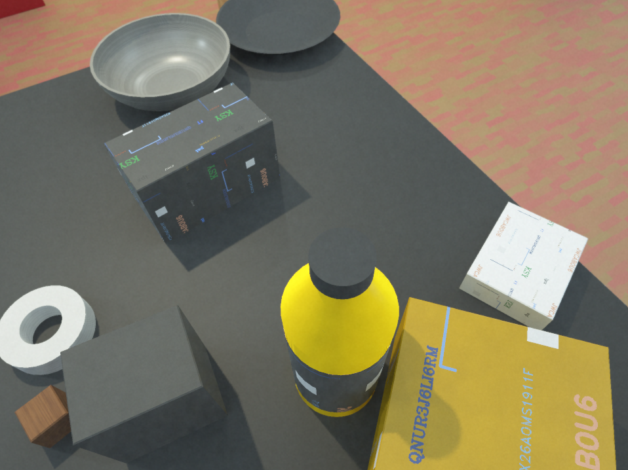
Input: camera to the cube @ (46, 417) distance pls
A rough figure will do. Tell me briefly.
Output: Looks like 31 cm.
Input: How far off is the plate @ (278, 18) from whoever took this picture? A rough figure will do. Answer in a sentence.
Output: It's roughly 60 cm from the lens.
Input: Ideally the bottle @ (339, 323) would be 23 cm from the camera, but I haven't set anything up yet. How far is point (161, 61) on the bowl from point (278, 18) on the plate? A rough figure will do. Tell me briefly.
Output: Looks like 17 cm.
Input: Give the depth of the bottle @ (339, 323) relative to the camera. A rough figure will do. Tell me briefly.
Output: 21 cm from the camera.
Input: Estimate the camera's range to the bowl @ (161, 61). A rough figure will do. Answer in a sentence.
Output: The depth is 55 cm.
